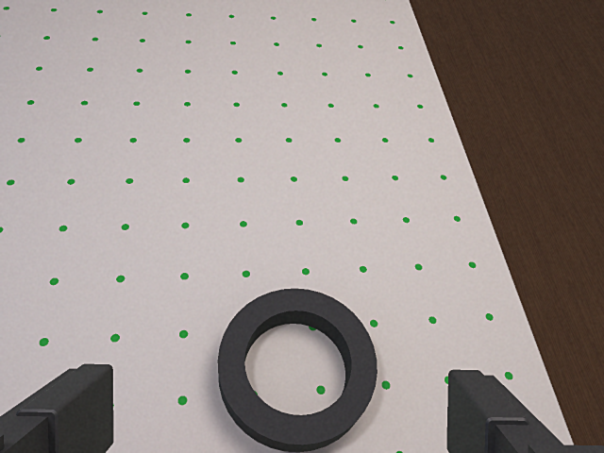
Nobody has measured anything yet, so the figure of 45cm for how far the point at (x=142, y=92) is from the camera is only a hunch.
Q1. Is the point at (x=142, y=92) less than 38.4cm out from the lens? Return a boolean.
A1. false

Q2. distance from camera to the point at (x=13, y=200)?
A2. It's about 44.7cm away.

